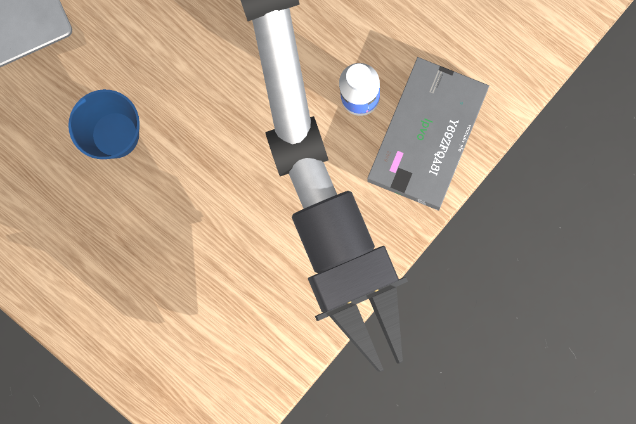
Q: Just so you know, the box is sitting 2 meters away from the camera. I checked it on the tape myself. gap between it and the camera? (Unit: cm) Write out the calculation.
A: Distance = 200.0 cm (your figure)
No estimate is needed, so the answer is 200.0 cm.
